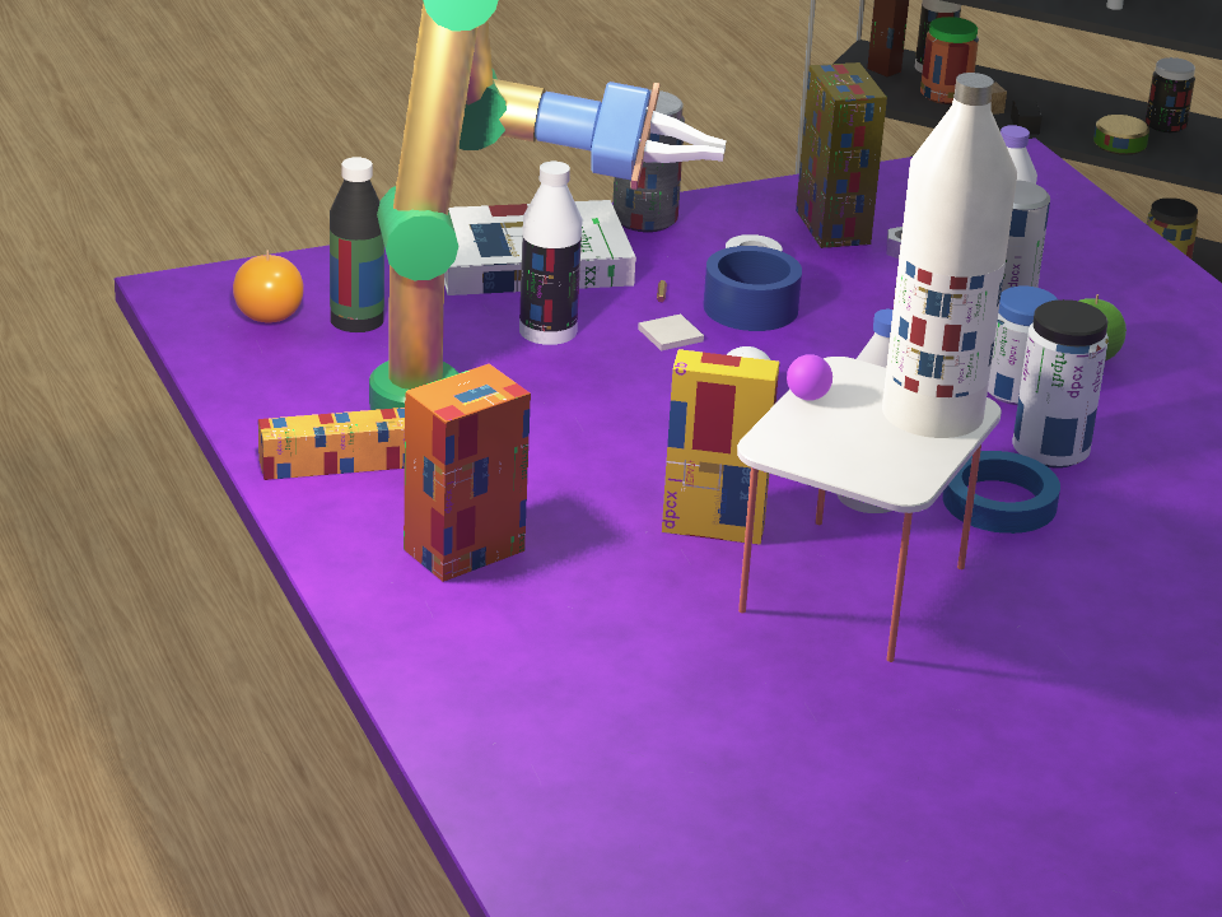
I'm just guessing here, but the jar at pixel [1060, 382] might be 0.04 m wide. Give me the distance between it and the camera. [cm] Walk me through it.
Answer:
Real size ≈ 7.2 cm
Edges: (1022, 377), (1099, 389)
Size in pixels = √((1099 − 1022)² + (389 − 377)²) = 78 px
Focal length ≈ 2750 px
Distance from the camera = focal length × real size / size in pixels = 2750 × 7.2 / 78 = 253.8 cm
